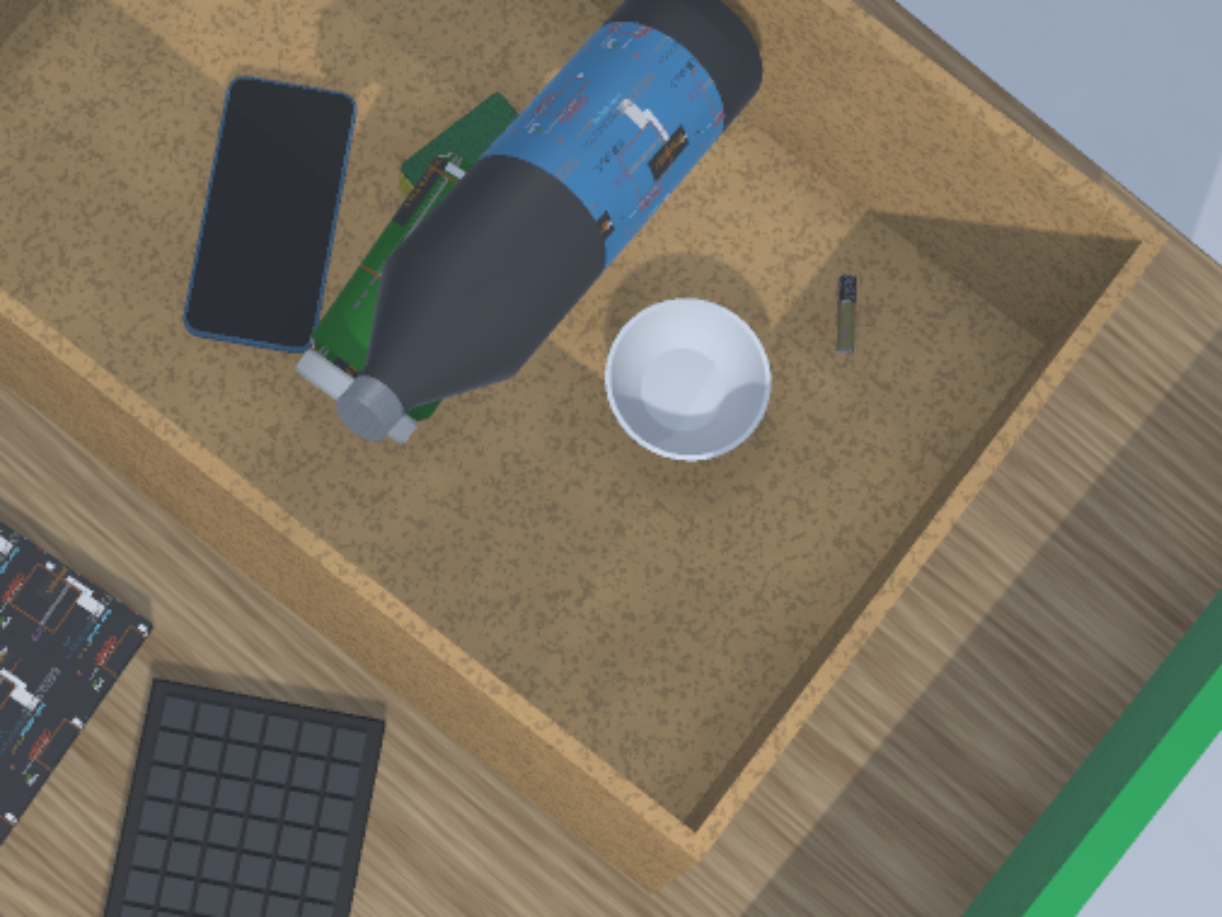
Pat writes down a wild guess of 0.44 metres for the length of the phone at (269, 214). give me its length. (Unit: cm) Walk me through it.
Depth: about 174.2 cm
Opposite edges: (246, 345), (293, 86)
Size in the image = sqrt((293 - 246)^2 + (345 - 86)^2) = 263 px
Focal length: about 3050 px
Actual size = depth * size in the image / focal length = 174.2 * 263 / 3050 = 15.0 cm
